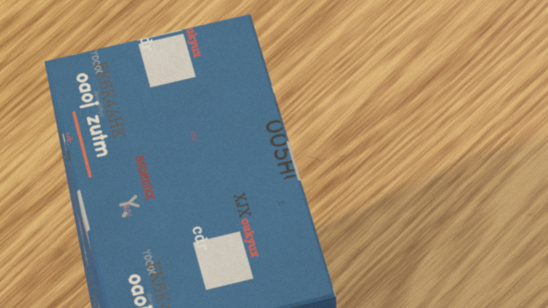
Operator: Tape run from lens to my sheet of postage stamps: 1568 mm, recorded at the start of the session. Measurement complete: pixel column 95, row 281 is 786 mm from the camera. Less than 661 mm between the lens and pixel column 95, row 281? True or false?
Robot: False
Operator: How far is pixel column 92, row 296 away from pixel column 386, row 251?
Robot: 117 mm
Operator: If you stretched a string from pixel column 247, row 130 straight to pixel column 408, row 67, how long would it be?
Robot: 216 mm
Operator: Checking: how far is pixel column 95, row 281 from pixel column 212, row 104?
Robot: 62 mm
